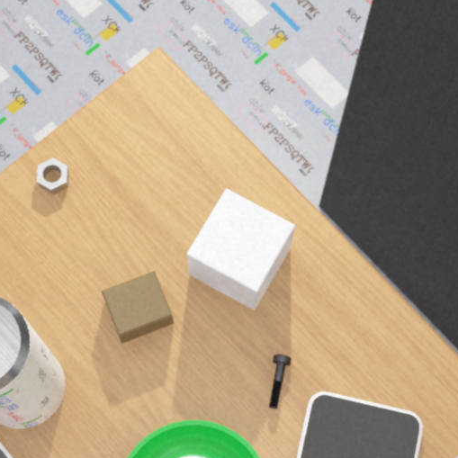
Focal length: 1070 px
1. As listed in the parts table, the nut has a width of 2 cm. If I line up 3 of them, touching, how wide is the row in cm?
6
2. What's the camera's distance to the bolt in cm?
62
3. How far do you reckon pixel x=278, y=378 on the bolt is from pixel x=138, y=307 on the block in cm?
9
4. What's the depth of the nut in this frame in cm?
65
